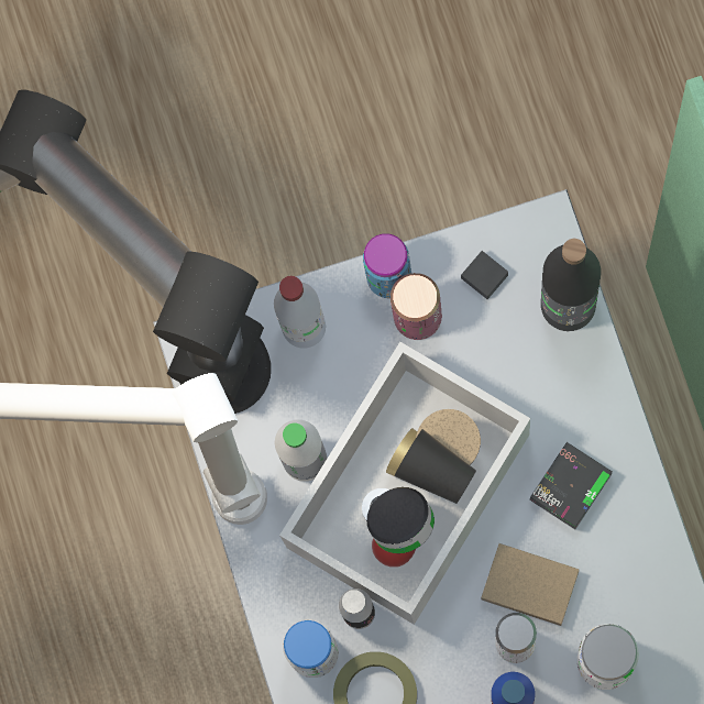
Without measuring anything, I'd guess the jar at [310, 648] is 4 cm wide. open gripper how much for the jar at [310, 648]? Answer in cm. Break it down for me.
Distance ≈ 342.1 cm
Edge pixels: (290, 664), (330, 633)
Size in pixels = sqrt((330 - 290)^2 + (664 - 633)^2) = 51 px
Focal length ≈ 2660 px
Real size = distance * size in pixels / focal length = 342.1 * 51 / 2660 = 6.6 cm
